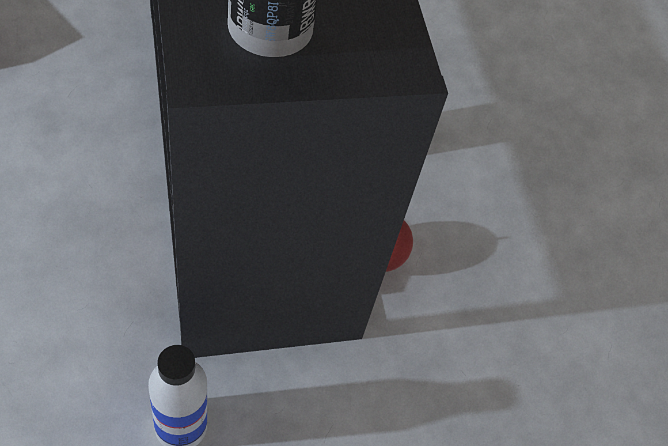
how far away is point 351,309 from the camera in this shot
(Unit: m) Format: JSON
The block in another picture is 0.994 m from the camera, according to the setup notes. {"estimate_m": 0.832}
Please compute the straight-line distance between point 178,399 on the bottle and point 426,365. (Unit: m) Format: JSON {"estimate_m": 0.282}
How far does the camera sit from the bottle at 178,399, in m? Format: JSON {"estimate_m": 0.715}
